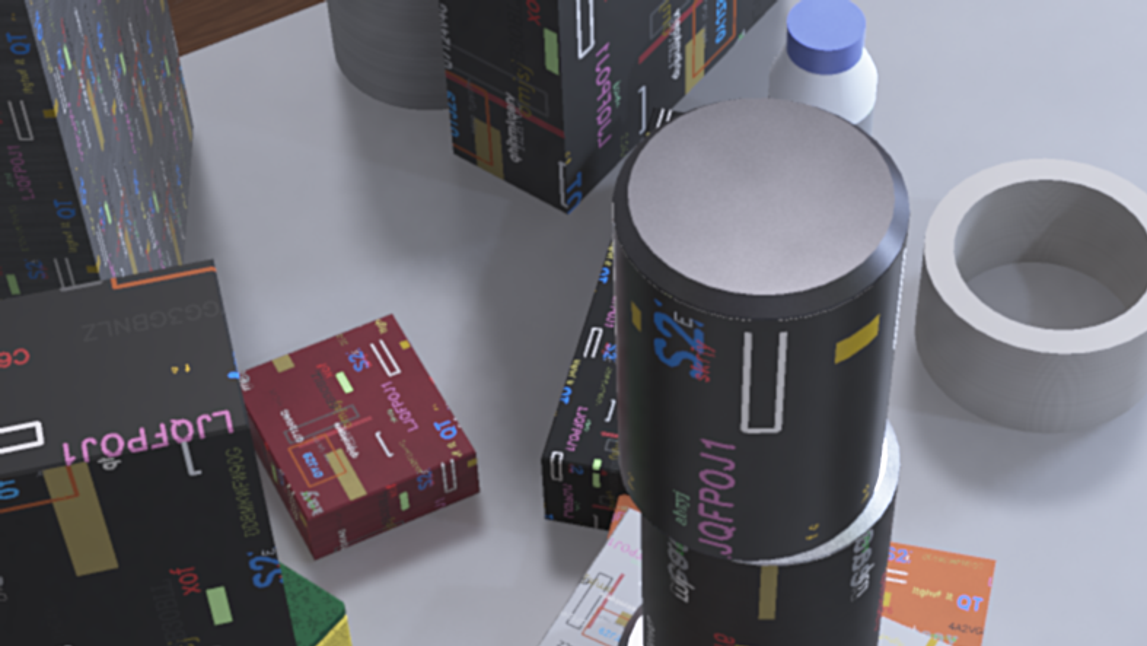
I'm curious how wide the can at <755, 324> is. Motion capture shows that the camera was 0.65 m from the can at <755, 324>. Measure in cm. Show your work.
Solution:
Distance = 65.0 cm (your figure)
Endpoints: (615, 329), (897, 329)
Apparent size = 897 - 615 = 282 px
Focal length ≈ 2560 px
Real size = distance * apparent size / focal length = 65.0 * 282 / 2560 = 7.2 cm
